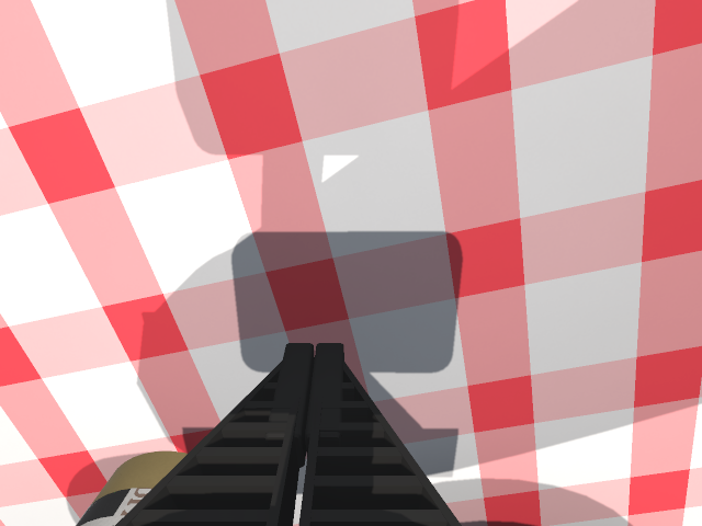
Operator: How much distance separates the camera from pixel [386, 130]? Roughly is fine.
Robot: Pixel [386, 130] sits 9 centimeters from the camera.
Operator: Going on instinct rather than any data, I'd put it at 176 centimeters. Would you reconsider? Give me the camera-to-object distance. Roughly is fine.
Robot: Relative to the camera, pixel [386, 130] sits at a depth of 9 centimeters.
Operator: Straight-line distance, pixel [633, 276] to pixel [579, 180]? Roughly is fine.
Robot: Measured point to point, pixel [633, 276] and pixel [579, 180] are 4 centimeters apart.
